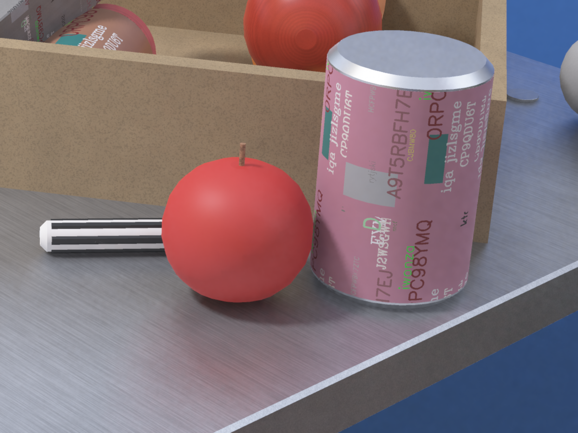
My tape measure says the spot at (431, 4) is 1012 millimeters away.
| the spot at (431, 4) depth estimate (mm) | 1012 |
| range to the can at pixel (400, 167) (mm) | 665 |
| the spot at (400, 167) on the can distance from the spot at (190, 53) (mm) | 357 |
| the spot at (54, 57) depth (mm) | 757 |
